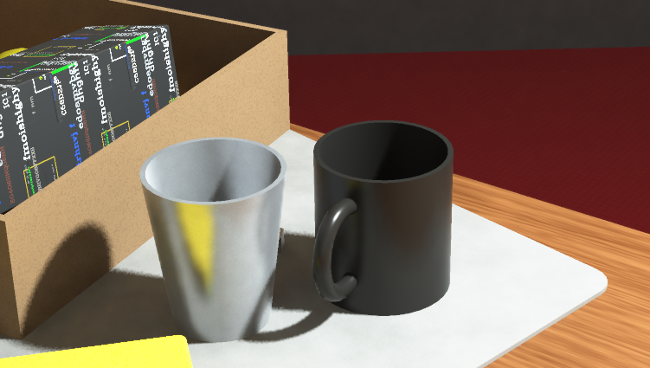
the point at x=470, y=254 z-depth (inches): 34.6
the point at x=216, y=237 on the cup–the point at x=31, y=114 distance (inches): 6.7
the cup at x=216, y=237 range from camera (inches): 29.9
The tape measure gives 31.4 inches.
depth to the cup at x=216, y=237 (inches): 31.4
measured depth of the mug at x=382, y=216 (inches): 32.7
